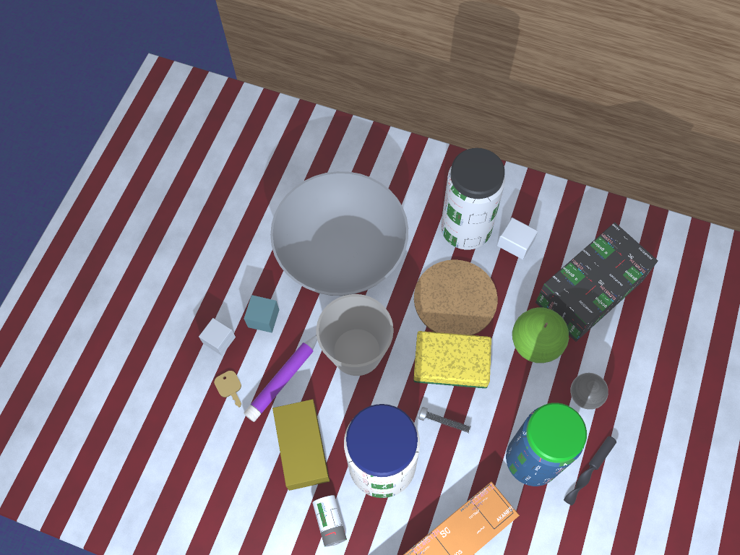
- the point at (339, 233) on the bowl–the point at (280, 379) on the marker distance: 21.1 centimeters
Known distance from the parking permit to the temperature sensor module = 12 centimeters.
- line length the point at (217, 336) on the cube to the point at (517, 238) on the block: 39.1 centimeters
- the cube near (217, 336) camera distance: 97.7 centimeters
